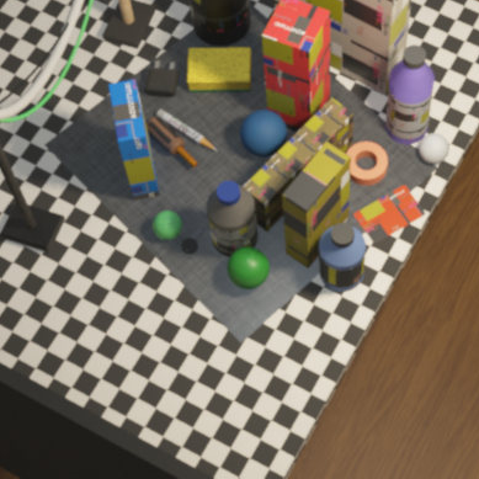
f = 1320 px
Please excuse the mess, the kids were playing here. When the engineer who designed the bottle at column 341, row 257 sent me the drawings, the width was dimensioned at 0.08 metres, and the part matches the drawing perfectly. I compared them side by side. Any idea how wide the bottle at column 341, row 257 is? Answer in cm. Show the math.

Actual span = 8.0 cm (as stated)
So the width is 8.0 cm.
